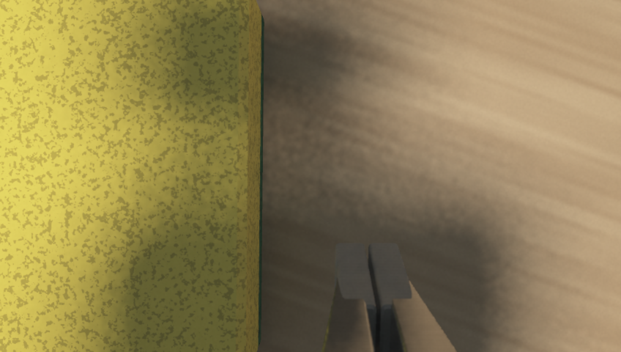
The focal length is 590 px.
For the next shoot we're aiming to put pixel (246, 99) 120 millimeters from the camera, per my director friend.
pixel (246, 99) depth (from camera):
134 millimeters
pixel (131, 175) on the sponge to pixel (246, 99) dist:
31 millimeters
